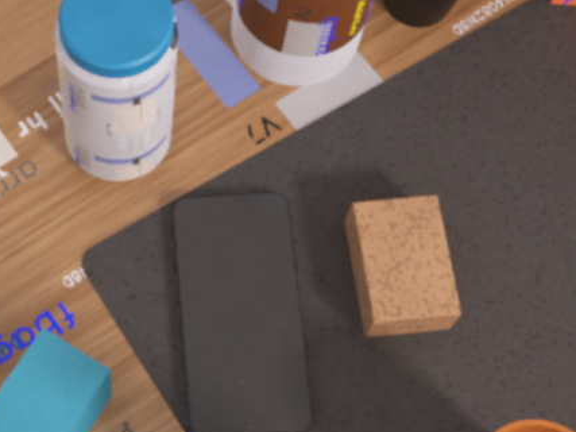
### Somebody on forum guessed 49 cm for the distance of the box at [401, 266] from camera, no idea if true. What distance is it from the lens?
I'd say 79.4 cm.

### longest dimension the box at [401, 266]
About 8.3 cm.

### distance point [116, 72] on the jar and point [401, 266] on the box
Just about 21.9 cm.

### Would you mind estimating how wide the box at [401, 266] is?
It's about 5.8 cm across.

